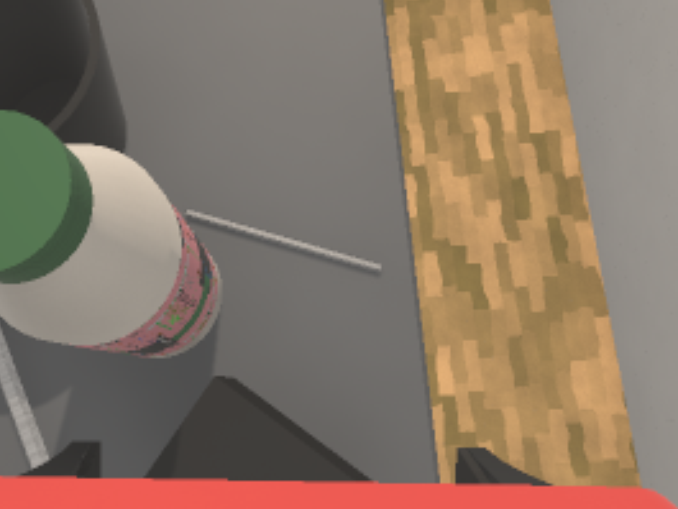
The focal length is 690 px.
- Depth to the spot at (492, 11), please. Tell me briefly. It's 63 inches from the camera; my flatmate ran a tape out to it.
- Using the given value, 63 inches.
